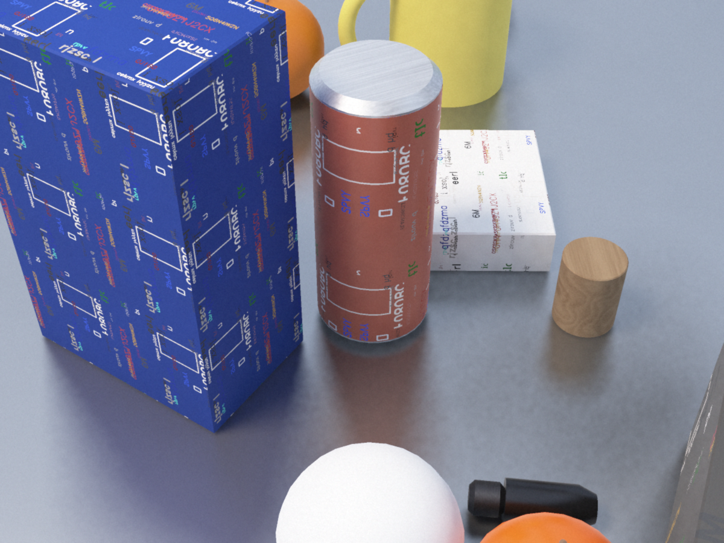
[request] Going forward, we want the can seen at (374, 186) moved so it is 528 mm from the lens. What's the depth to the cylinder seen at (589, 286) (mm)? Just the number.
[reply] 451
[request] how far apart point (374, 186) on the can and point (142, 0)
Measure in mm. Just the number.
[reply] 113
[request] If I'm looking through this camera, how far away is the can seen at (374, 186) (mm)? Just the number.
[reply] 402
